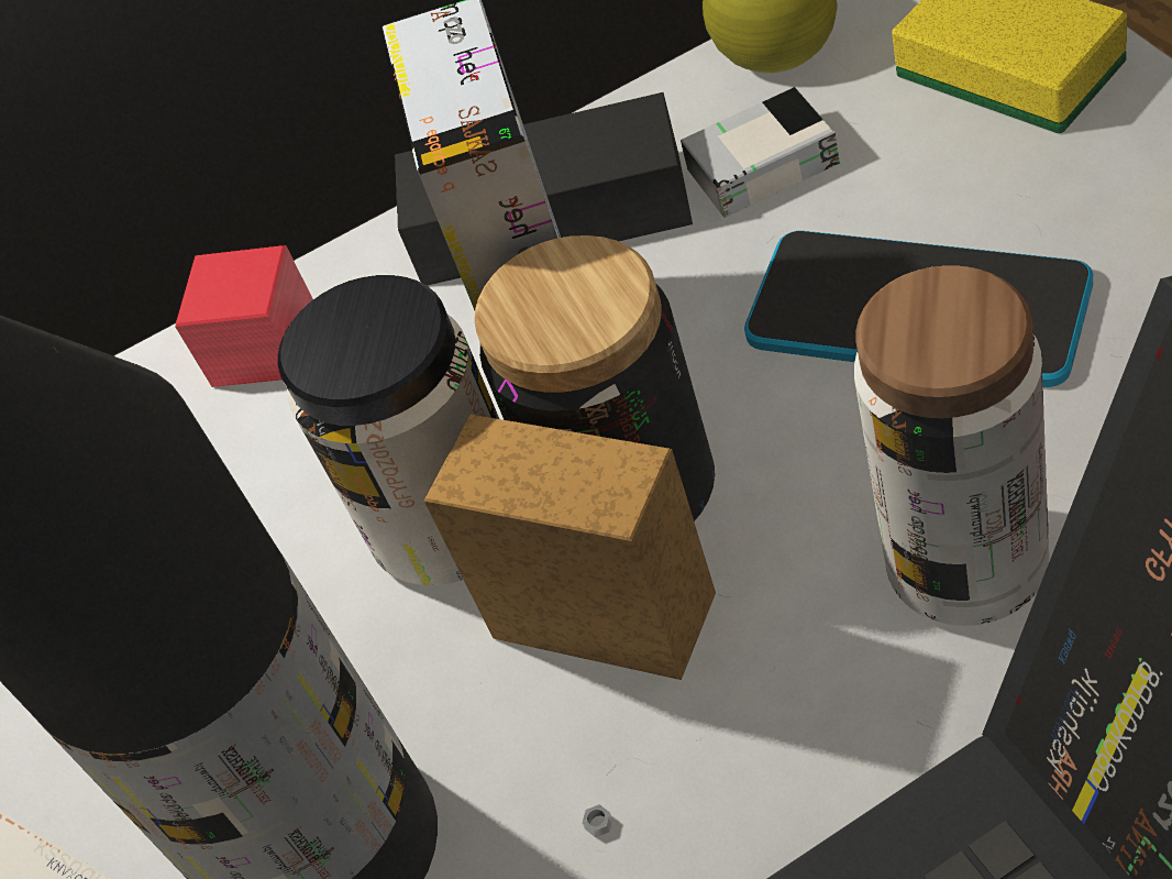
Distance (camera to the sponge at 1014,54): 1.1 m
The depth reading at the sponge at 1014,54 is 1.1 m.
